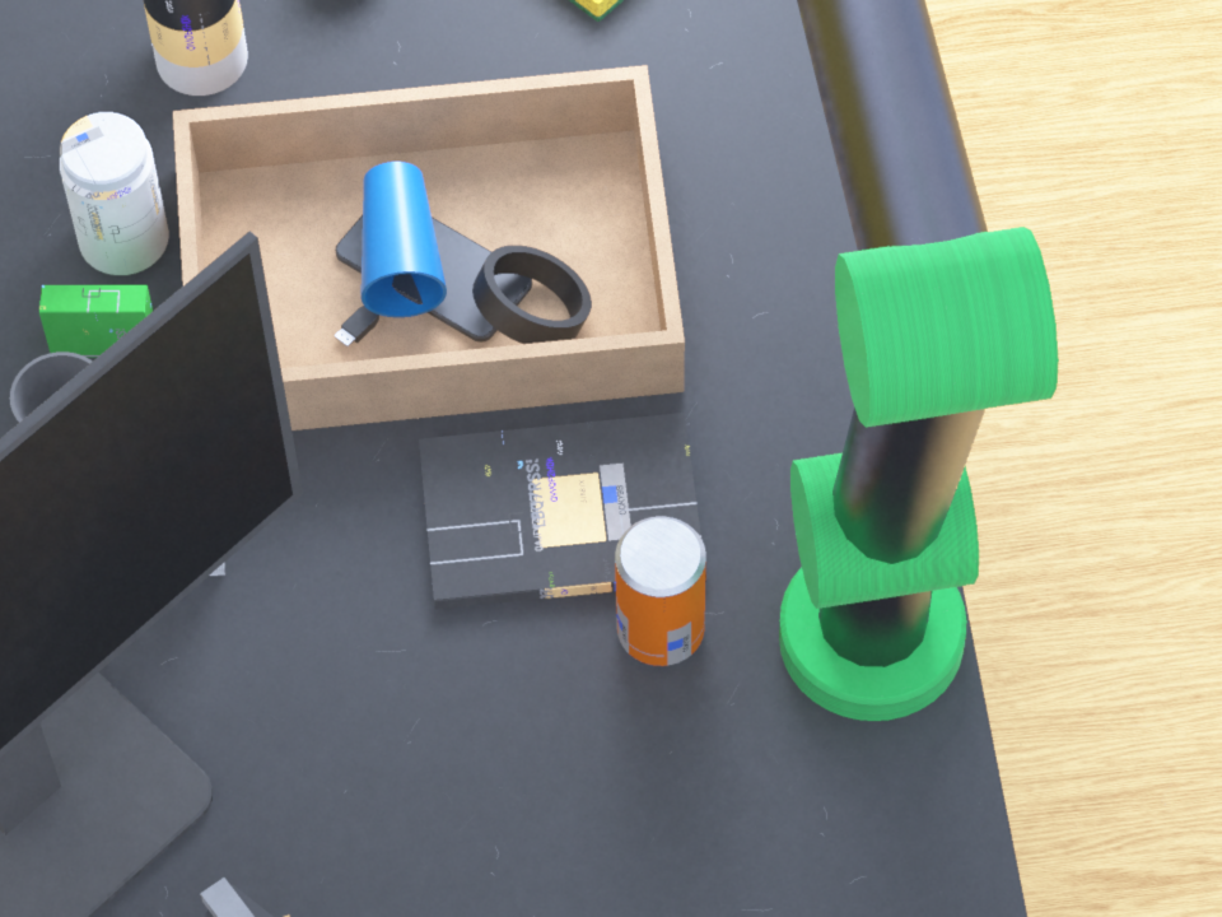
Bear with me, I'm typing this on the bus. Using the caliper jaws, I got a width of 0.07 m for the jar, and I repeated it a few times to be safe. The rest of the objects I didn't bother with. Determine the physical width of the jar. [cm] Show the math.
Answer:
True span ≈ 7.0 cm (given)
Answer: 7.0 cm
